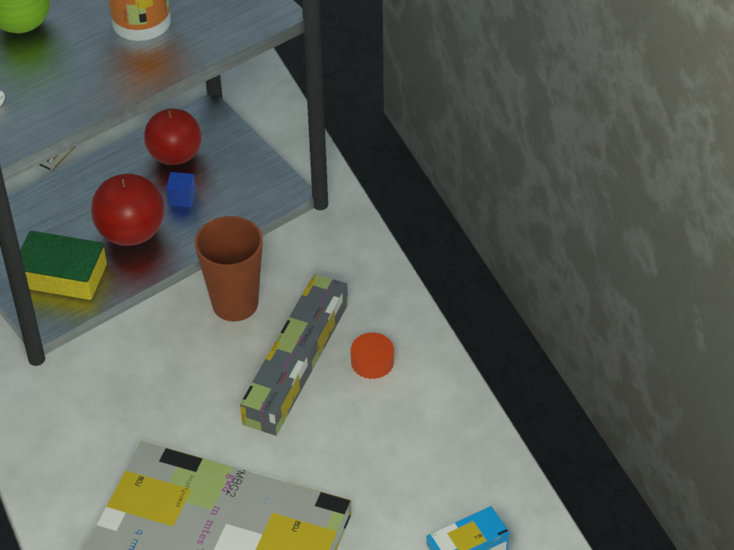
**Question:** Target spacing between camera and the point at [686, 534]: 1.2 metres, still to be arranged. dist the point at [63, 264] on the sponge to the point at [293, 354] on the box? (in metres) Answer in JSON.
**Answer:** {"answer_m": 0.29}

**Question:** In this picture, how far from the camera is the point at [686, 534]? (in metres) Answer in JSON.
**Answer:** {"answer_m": 2.54}

